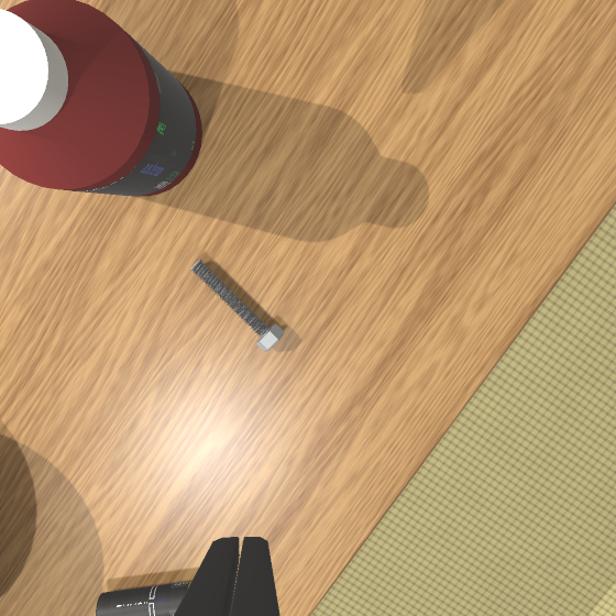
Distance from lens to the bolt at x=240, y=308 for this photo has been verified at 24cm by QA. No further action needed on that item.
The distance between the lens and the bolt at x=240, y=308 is 24cm.
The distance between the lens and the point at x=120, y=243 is 24cm.
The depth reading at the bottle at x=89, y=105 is 15cm.
